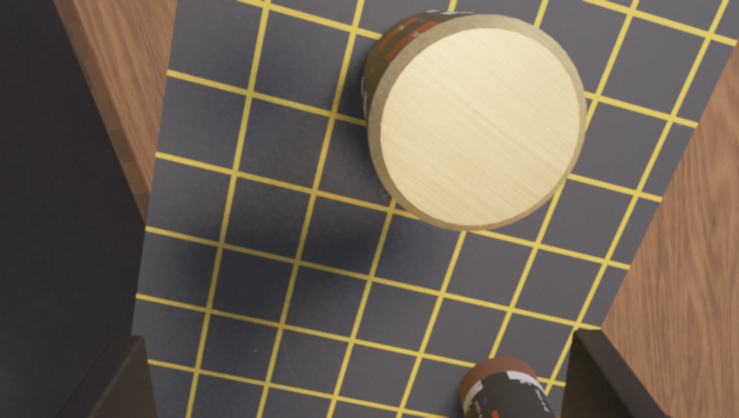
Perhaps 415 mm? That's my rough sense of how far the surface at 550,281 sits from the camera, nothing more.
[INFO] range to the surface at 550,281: 327 mm
